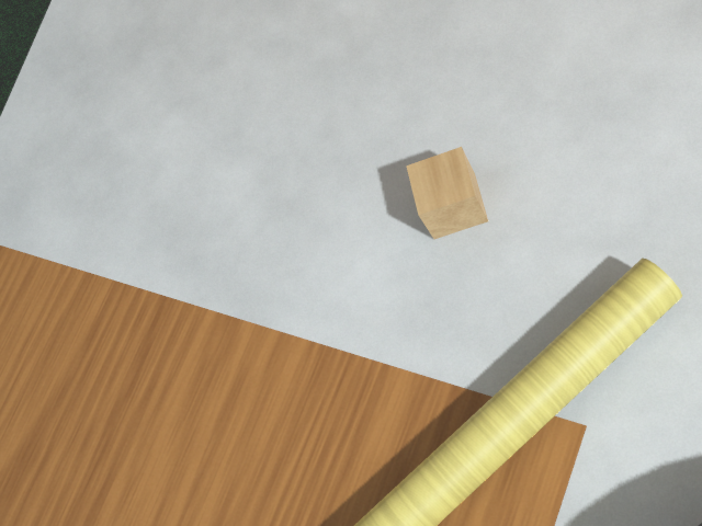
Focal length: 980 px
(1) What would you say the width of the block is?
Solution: ~32 millimeters
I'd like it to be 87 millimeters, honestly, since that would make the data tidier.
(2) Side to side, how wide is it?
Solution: ~32 millimeters
